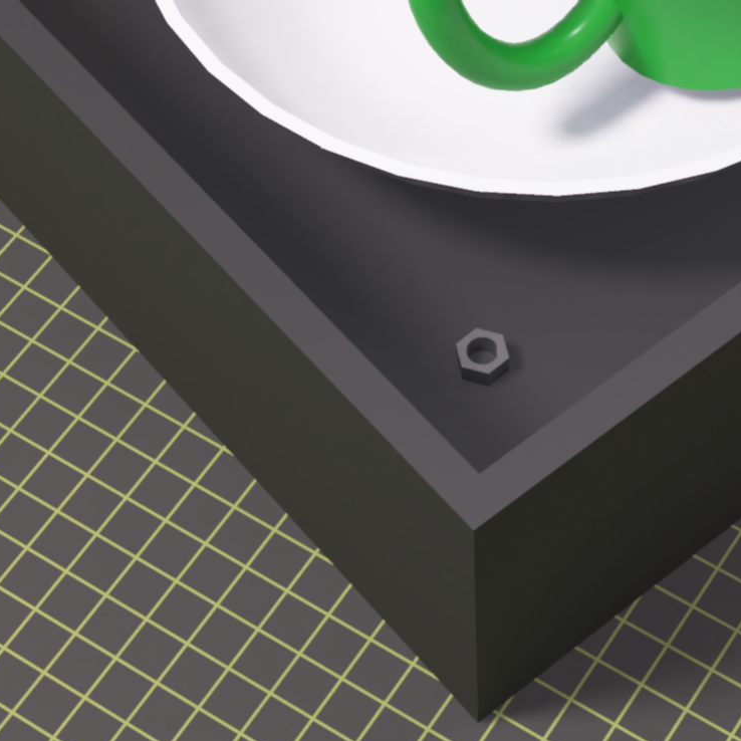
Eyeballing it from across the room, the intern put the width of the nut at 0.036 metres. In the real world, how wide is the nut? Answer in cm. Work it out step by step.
Depth ≈ 46.3 cm
Edges: (458, 363), (506, 350)
Size in the image = √((506 − 458)² + (363 − 350)²) = 50 px
Focal length ≈ 2330 px
Real size = depth × size in the image ÷ focal length = 46.3 × 50 ÷ 2330 = 1.0 cm
